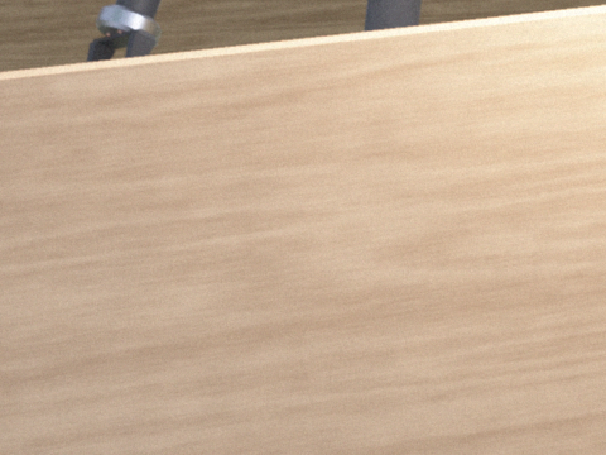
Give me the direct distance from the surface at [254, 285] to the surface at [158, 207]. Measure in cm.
roughly 12 centimetres
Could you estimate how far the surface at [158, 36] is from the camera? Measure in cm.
roughly 287 centimetres
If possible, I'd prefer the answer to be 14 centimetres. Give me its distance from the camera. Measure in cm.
roughly 287 centimetres
